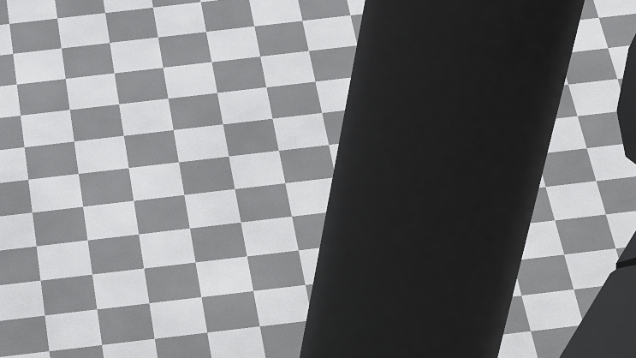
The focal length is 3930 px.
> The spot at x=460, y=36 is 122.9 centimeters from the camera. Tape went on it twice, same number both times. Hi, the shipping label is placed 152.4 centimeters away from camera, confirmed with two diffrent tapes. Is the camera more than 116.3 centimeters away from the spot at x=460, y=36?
Yep.
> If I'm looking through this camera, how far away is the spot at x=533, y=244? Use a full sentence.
The spot at x=533, y=244 has a depth from the camera of 190 centimeters.
